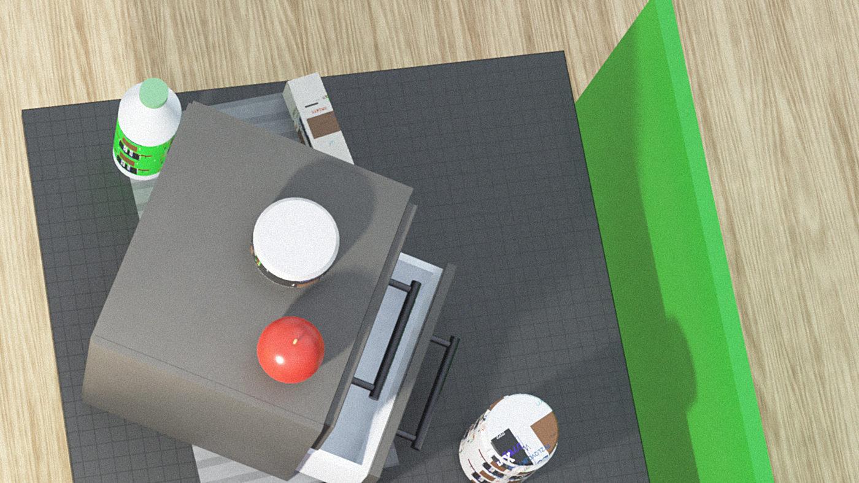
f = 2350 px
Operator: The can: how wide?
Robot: about 8 centimetres
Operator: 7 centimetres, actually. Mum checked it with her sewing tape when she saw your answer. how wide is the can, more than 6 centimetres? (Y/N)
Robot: Y
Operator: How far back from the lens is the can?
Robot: about 192 centimetres
